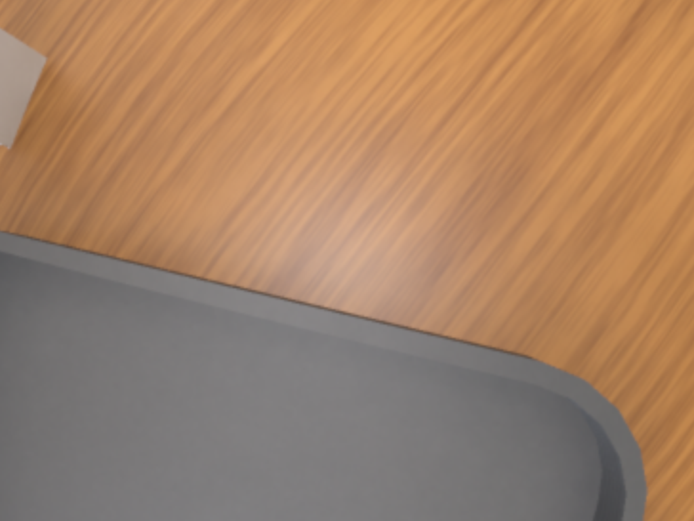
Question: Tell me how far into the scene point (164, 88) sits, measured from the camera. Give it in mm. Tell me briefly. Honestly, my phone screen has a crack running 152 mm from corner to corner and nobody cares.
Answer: Roughly 211 mm from the viewpoint.

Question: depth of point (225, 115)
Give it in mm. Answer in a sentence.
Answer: It's roughly 206 mm from the lens.

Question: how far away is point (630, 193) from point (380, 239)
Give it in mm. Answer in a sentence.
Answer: My estimate is 83 mm.

